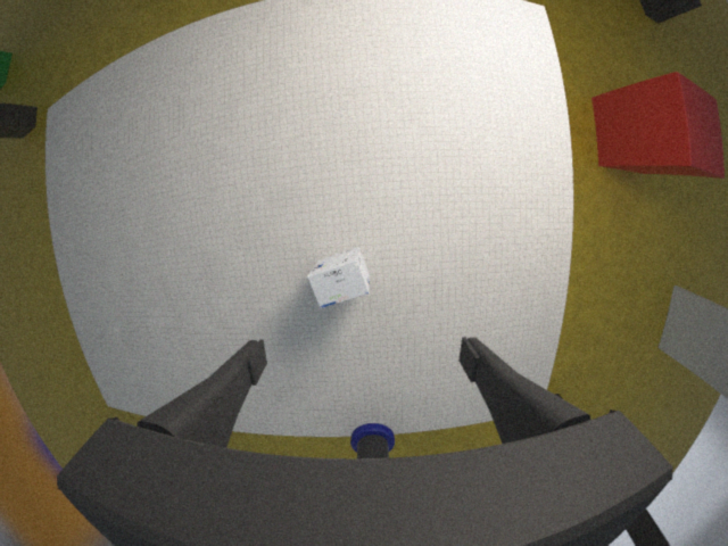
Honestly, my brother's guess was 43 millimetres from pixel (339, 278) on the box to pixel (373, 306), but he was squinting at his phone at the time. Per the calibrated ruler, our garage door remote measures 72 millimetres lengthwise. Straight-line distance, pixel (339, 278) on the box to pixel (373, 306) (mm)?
roughly 127 mm

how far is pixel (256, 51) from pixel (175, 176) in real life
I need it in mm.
roughly 246 mm

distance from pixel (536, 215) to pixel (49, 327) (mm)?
roughly 2690 mm

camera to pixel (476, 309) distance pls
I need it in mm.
roughly 466 mm

